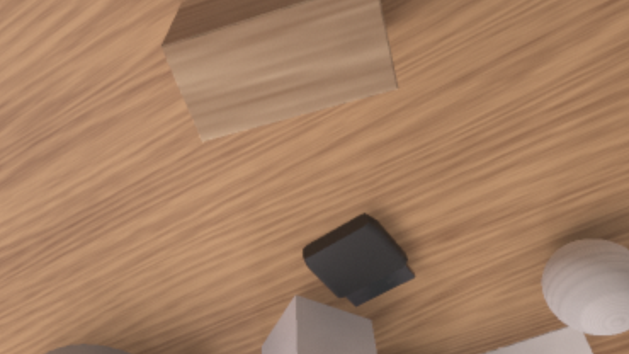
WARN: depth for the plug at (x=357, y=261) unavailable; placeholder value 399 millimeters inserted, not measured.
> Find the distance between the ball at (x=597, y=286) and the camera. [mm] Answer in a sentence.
The depth is 242 millimeters.
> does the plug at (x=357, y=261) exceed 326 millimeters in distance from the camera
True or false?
false
